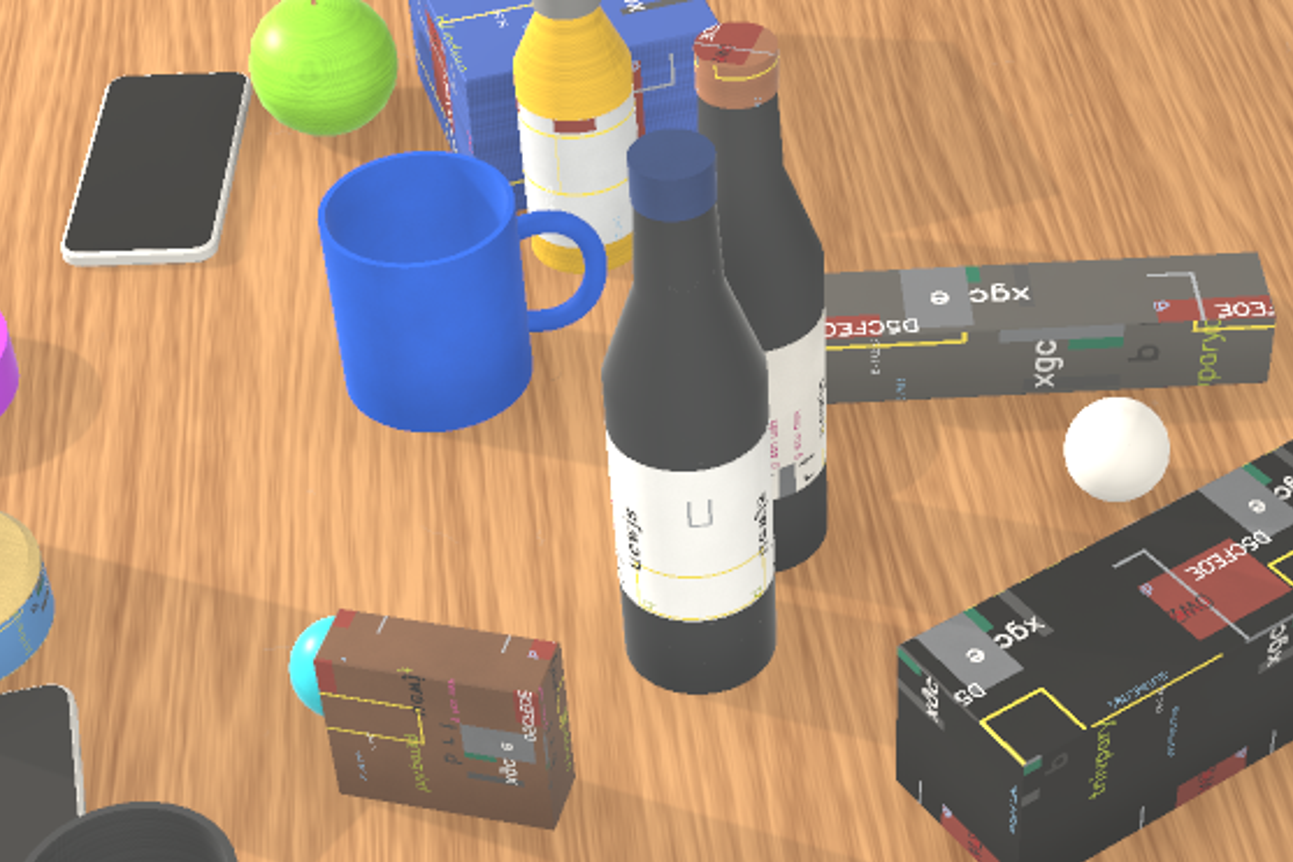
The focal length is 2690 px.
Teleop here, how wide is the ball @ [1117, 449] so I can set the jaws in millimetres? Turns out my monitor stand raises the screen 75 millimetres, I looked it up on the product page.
Around 41 millimetres
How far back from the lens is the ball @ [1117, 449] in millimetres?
Around 1080 millimetres
